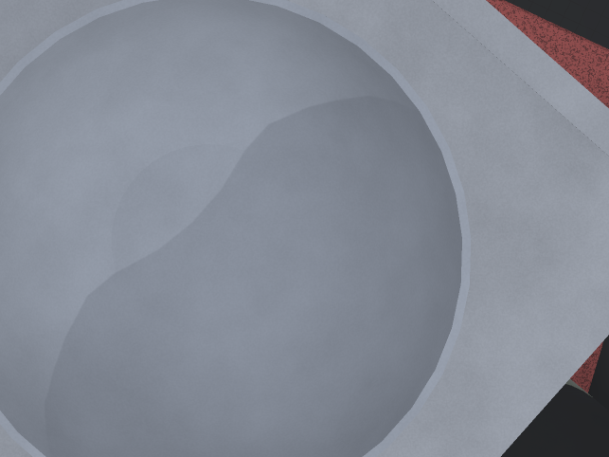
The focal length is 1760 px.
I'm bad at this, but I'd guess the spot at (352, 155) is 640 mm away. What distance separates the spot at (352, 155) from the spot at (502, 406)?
115 mm

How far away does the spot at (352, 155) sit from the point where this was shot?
656 mm

